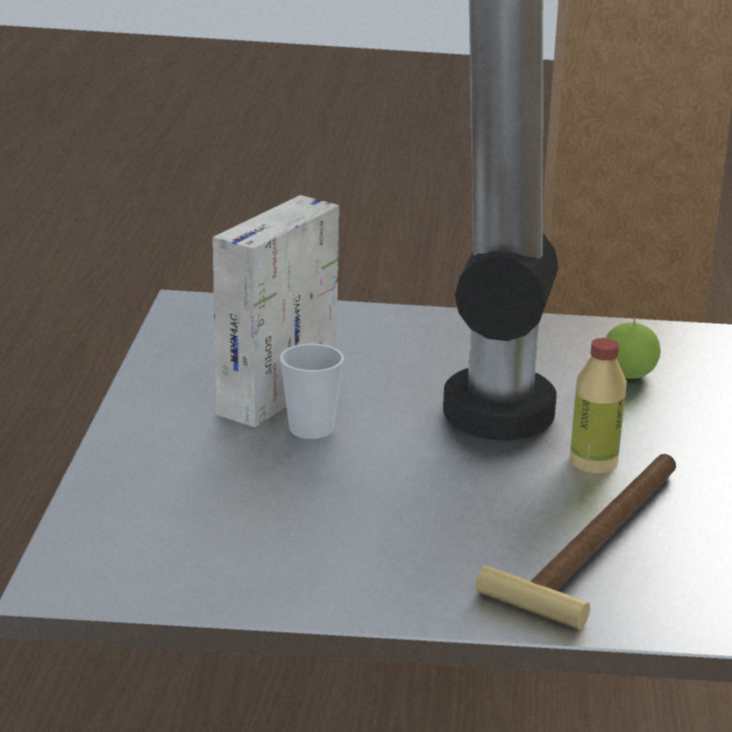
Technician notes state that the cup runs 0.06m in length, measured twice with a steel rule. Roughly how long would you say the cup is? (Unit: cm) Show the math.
Physical size = 6.0 cm (from the question)
There's nothing to calculate: the length is 6.0 cm.
